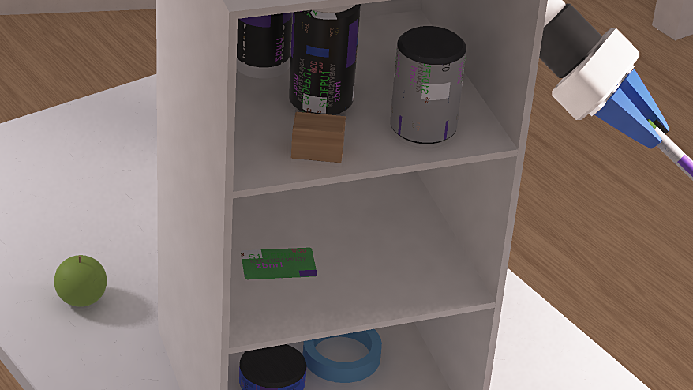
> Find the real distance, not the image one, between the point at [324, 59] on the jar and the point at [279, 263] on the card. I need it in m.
Approximately 0.3 m
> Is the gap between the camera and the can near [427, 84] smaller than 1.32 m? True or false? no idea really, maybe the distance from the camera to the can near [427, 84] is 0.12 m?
False
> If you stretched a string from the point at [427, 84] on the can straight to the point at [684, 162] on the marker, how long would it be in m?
Approximately 0.5 m
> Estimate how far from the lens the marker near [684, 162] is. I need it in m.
Approximately 2.21 m
